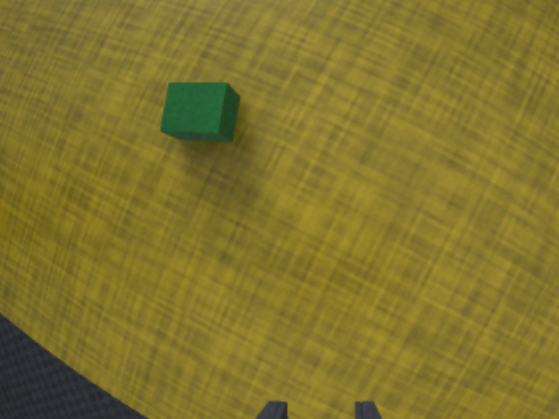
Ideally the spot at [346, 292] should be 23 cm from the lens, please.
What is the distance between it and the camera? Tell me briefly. Around 21.1 cm.
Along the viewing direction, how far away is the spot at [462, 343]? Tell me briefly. Looks like 19.7 cm.
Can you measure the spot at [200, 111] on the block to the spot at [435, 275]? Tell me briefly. Straight line: 15 cm.
